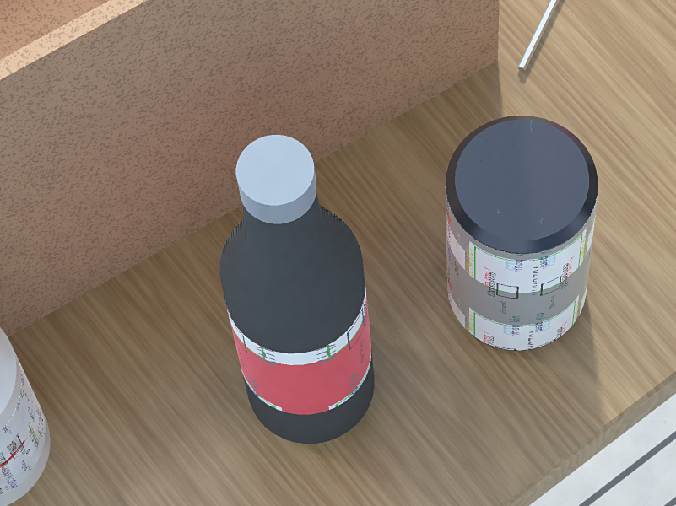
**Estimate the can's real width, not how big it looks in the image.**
0.064m

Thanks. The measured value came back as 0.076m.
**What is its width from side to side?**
0.076m

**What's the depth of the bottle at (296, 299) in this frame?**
1.176m

